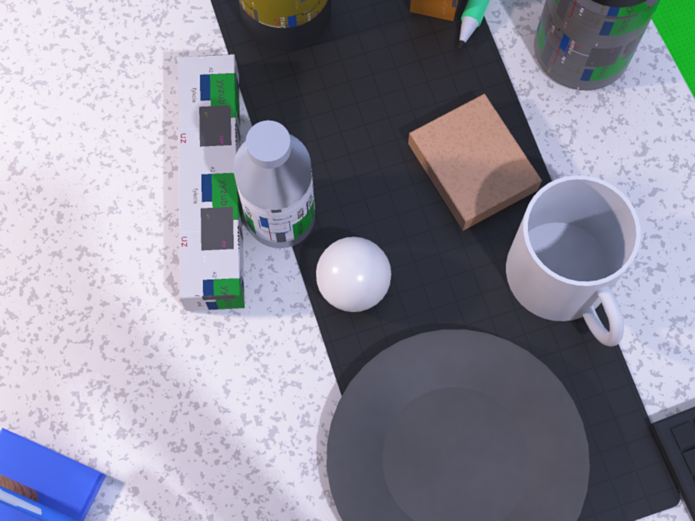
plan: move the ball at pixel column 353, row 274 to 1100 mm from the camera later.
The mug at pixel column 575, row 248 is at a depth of 917 mm.
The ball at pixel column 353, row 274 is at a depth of 857 mm.
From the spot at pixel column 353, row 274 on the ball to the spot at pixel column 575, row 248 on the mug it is 185 mm.
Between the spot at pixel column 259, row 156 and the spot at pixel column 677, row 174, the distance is 361 mm.
